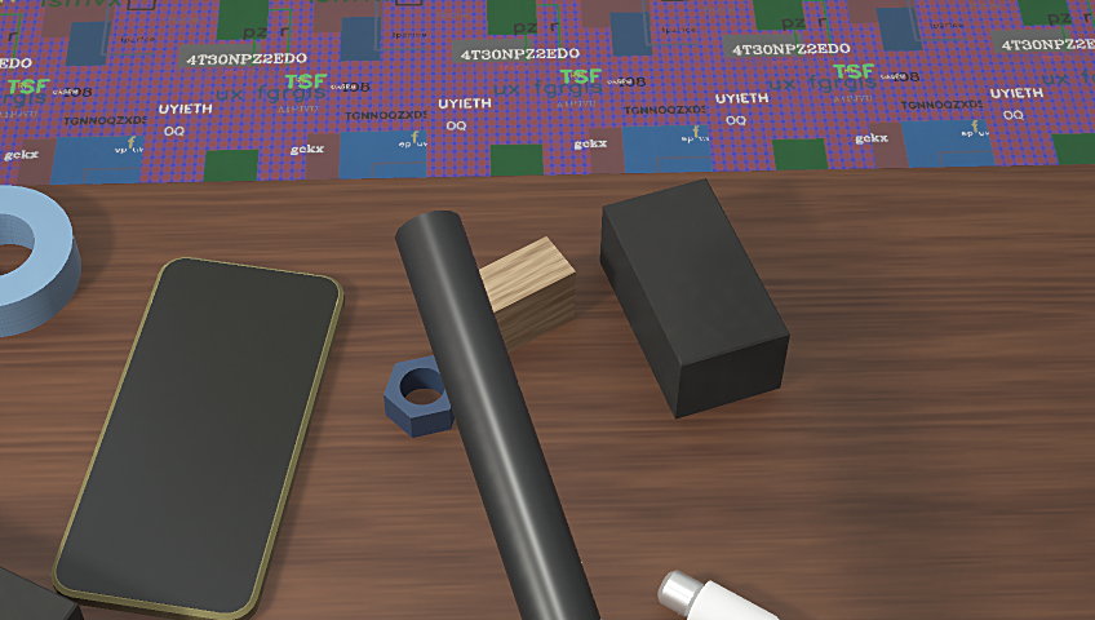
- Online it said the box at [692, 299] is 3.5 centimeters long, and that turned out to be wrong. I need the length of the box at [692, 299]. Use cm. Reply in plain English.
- The true length of the box at [692, 299], not its pixel size, is 8.7 cm.
